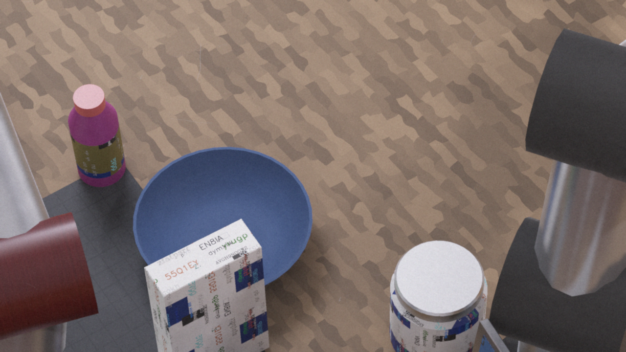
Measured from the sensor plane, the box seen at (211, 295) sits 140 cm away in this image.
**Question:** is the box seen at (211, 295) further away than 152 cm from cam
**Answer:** No

